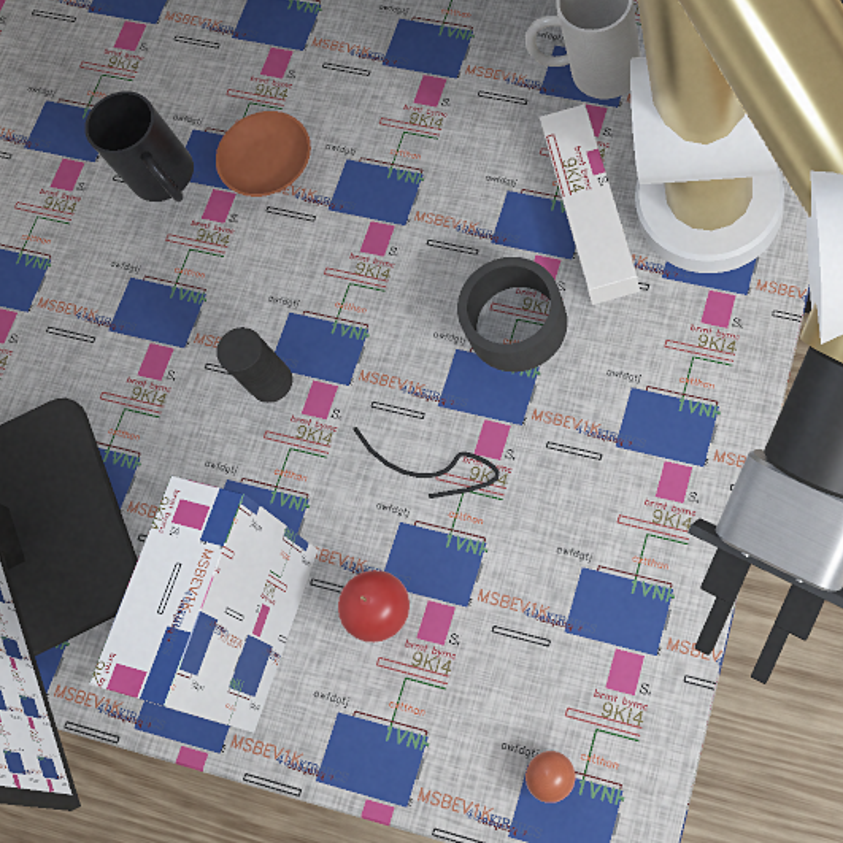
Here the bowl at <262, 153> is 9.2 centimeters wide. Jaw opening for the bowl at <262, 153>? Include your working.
Real size = 9.2 cm (given)
So the width is 9.2 cm.
